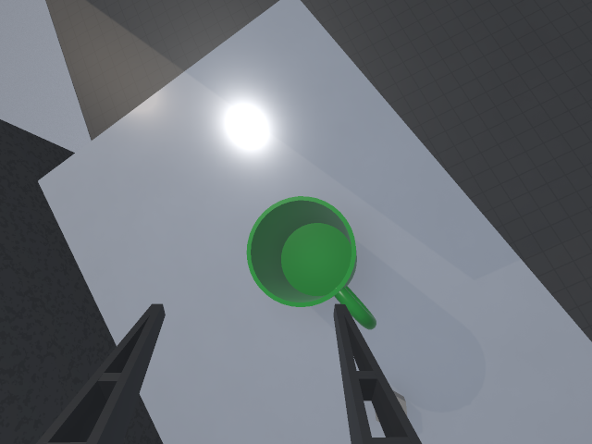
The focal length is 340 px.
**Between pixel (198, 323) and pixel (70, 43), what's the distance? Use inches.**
15.3

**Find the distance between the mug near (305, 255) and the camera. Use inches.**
13

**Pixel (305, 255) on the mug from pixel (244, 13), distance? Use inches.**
11.4

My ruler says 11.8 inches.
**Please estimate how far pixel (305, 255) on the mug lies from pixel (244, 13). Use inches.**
11.8

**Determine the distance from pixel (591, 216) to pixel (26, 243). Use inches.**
34.4

